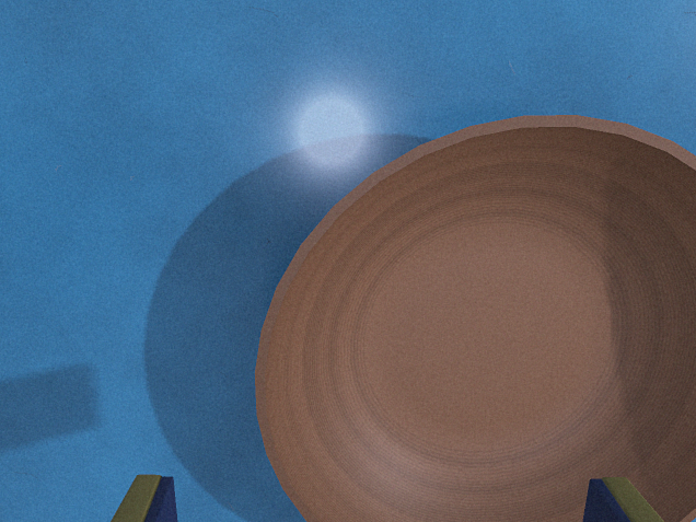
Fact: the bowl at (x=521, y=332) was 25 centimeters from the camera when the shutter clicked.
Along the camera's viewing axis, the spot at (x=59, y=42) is 20 centimeters out.
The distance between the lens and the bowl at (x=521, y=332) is 25 centimeters.
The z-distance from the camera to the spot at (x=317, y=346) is 23 centimeters.
